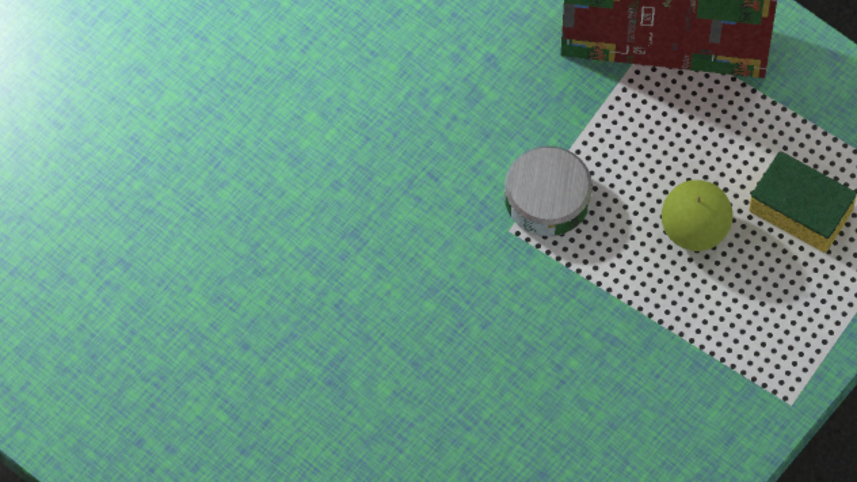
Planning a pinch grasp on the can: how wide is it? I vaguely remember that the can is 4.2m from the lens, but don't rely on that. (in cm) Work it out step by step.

Depth ≈ 404.3 cm
Opposite edges: (505, 190), (591, 190)
Apparent span = 591 − 505 = 86 px
Focal length ≈ 4160 px
Actual span = depth × apparent span / focal length = 404.3 × 86 / 4160 = 8.4 cm
